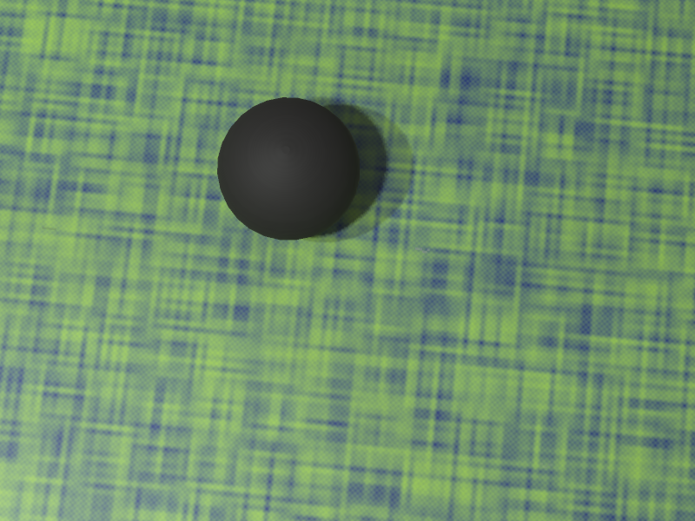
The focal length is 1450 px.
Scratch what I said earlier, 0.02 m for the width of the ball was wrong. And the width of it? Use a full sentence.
In reality, the ball is 0.037 m wide.

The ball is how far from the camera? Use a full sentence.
The ball sits 0.366 m from the camera.

